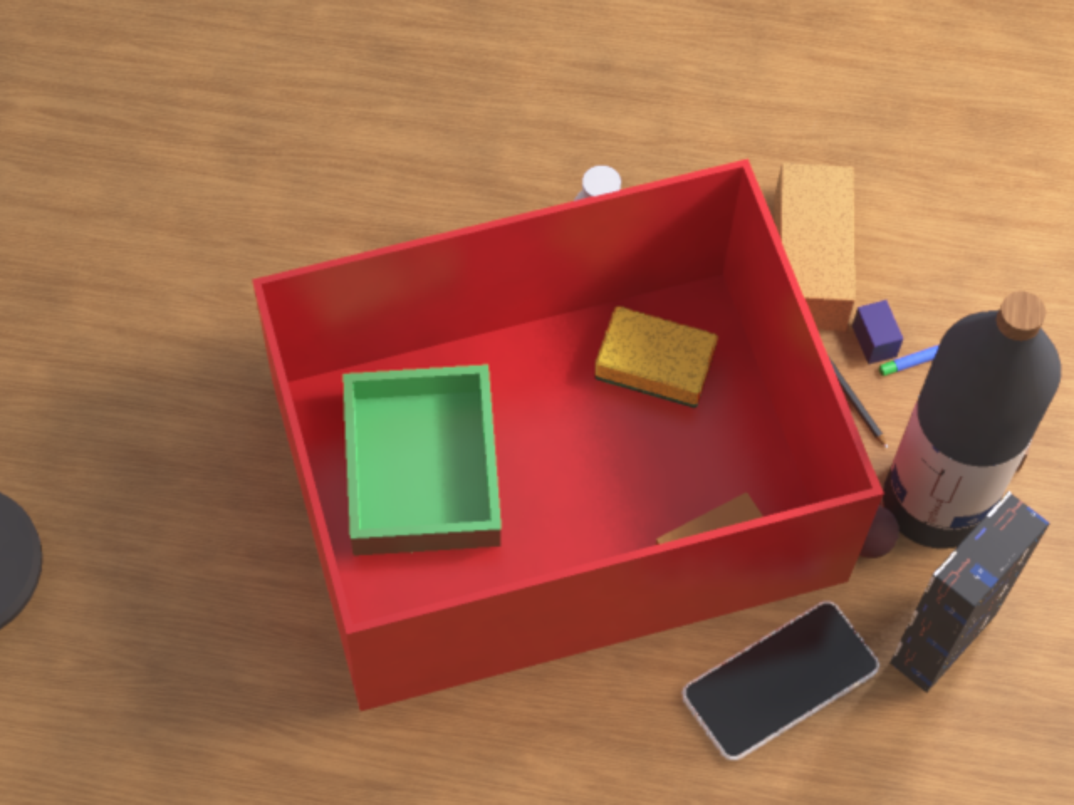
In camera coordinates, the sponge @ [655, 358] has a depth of 1.73 m.
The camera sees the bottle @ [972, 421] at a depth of 1.49 m.
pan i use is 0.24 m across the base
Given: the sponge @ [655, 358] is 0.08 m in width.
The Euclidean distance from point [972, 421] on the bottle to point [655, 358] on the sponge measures 0.29 m.
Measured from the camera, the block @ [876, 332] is 1.61 m away.
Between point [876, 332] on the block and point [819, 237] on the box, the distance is 0.09 m.
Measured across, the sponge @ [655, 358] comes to 0.08 m.
